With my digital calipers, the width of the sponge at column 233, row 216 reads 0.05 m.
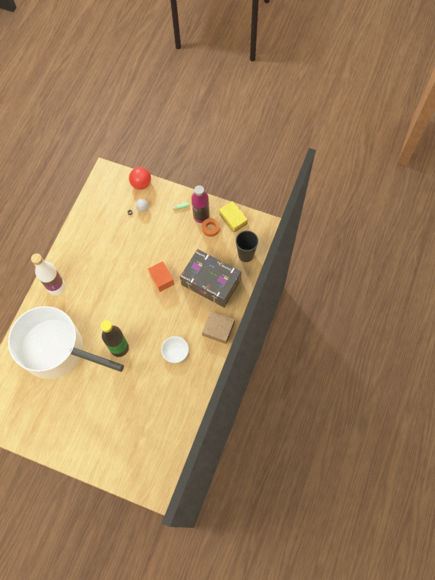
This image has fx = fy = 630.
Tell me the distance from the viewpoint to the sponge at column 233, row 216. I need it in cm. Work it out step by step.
Actual size ~ 5.0 cm (given)
Edge pixels: (226, 222), (240, 210)
Size in the image = sqrt((240 - 226)**2 + (222 - 210)**2) = 18 px
Distance from the camera = focal length * actual size / size in the image = 630 * 5.0 / 18 = 175.0 cm
